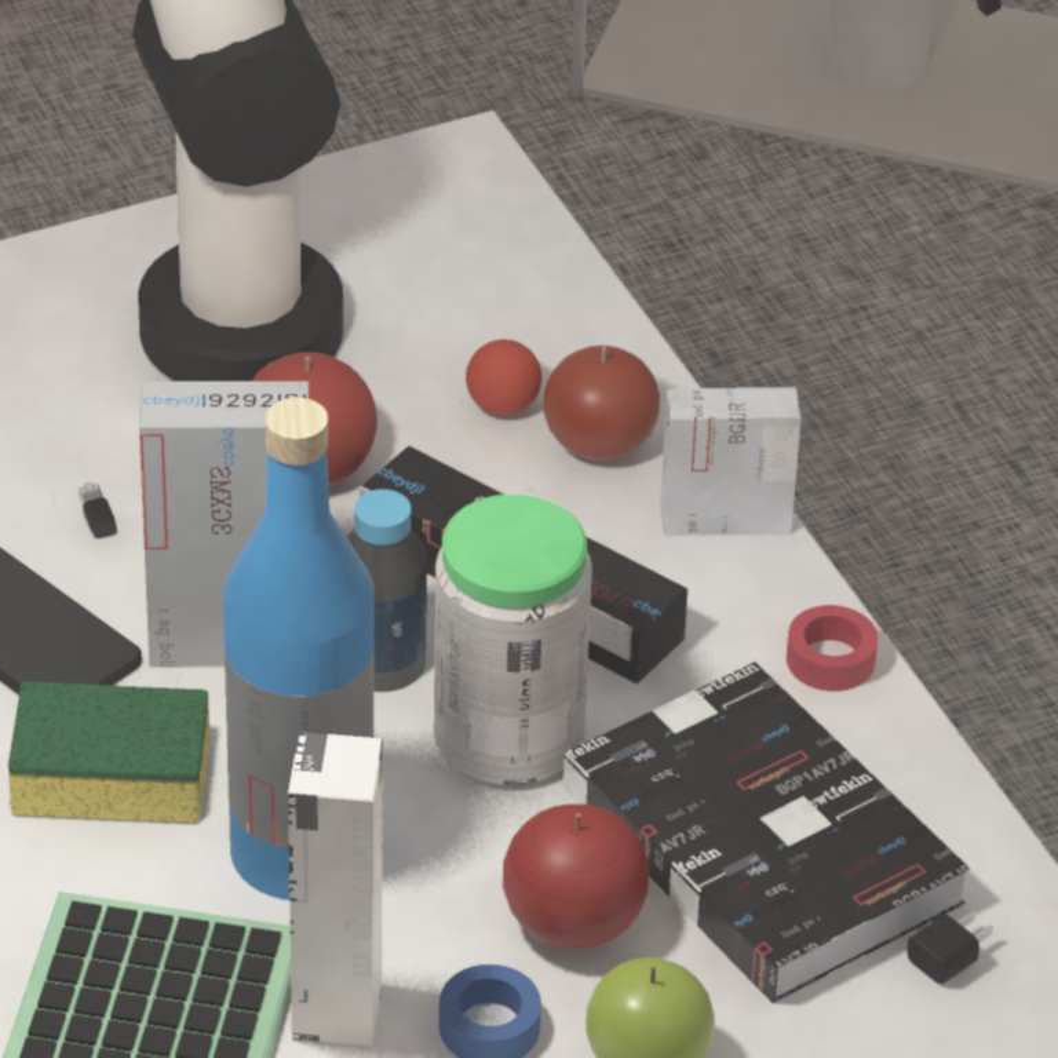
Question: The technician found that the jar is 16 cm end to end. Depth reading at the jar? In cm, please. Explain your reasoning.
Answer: Actual span = 16.0 cm (given)
Endpoints: (510, 784), (515, 495)
Apparent span = √((515 - 510)² + (784 - 495)²) = 289 px
Focal length ≈ 4570 px
Distance = focal length × actual span / apparent span = 4570 × 16.0 / 289 = 253.0 cm
